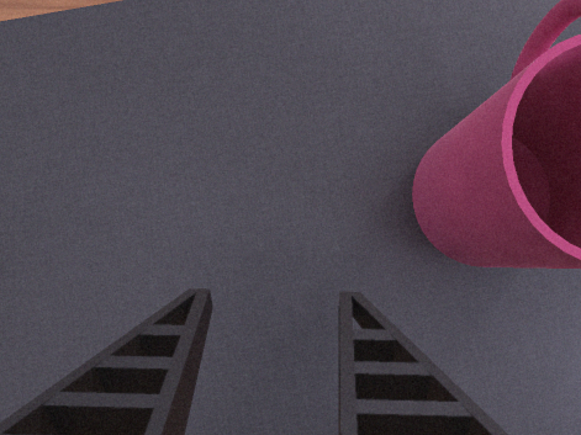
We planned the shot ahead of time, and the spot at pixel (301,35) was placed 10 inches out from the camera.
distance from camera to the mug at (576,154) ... 8.5 inches
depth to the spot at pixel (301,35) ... 10 inches
